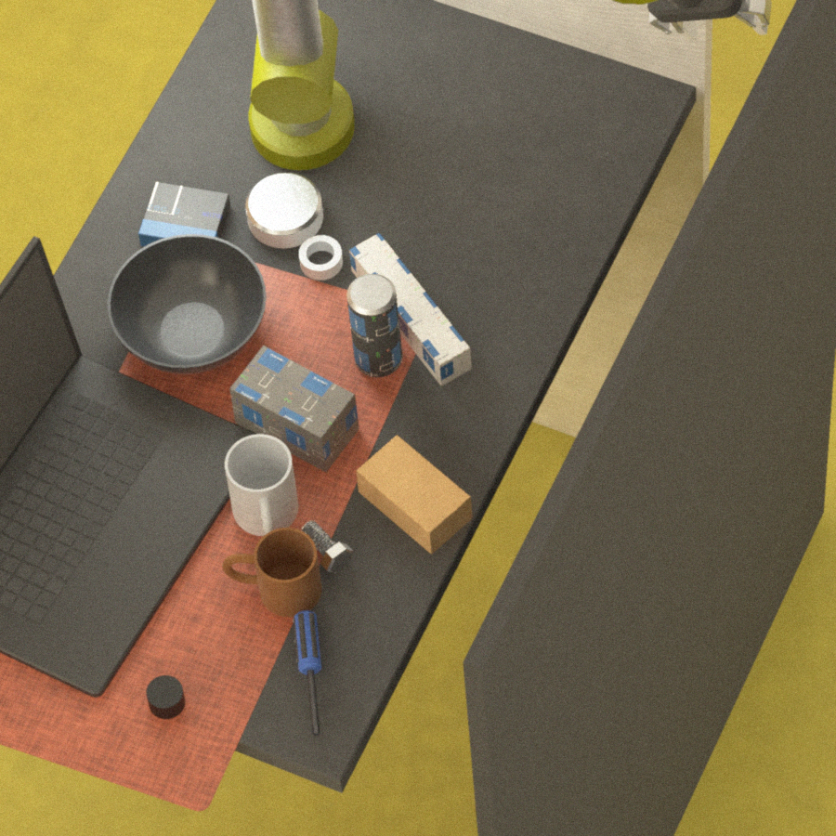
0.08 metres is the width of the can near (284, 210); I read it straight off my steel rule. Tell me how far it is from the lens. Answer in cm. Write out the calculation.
True span = 8.0 cm (given)
Opposite edges: (246, 210), (321, 210)
Span in pixels = 321 − 246 = 75 px
Focal length ≈ 3970 px
Depth = focal length × true span ÷ span in pixels = 3970 × 8.0 ÷ 75 = 423.5 cm
